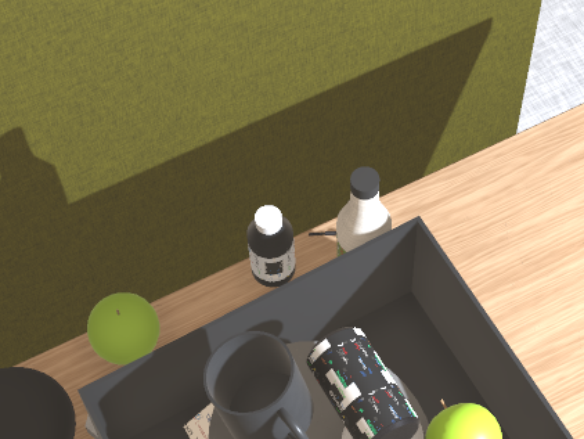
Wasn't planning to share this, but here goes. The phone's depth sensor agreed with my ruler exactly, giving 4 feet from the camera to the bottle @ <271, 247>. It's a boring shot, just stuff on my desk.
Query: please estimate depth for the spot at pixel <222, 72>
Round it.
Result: Approximately 5 feet.
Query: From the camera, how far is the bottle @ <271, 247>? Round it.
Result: 4 feet.
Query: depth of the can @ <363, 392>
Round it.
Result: Approximately 4 feet.
